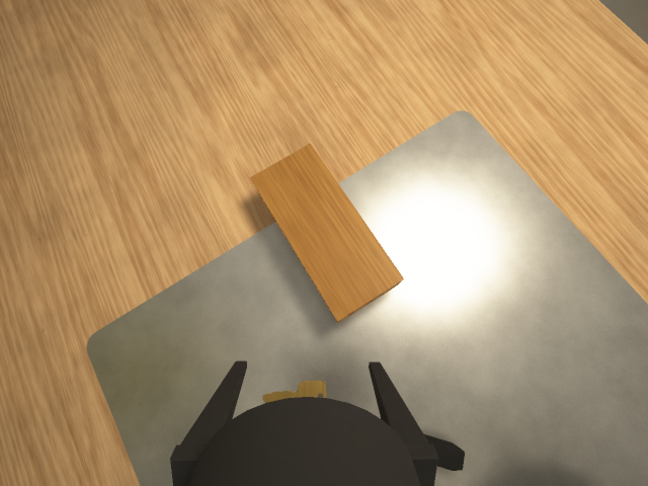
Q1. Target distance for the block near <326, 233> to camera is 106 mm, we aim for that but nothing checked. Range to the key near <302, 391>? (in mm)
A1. 242 mm.

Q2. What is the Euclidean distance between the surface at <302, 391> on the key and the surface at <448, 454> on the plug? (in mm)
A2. 105 mm.

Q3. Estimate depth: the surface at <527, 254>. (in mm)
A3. 263 mm.

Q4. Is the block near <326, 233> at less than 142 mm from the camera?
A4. No.

